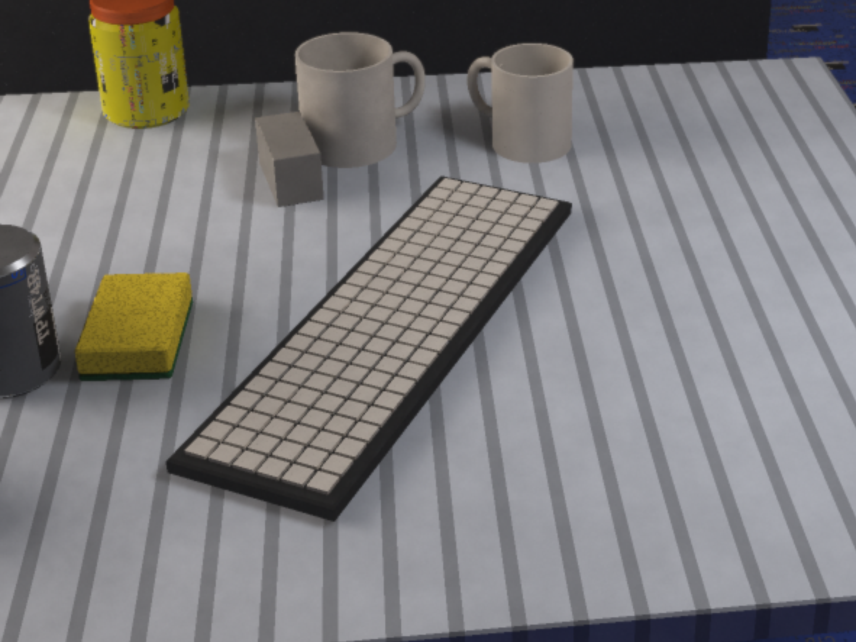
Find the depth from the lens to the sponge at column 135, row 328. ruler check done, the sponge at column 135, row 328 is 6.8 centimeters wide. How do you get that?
Actual span: about 6.8 cm (your figure)
Opposite edges: (84, 326), (186, 326)
Span in the image = 186 - 84 = 102 px
Focal length: about 1500 px
Distance from the camera = focal length * actual span / span in the image = 1500 * 6.8 / 102 = 100.0 cm
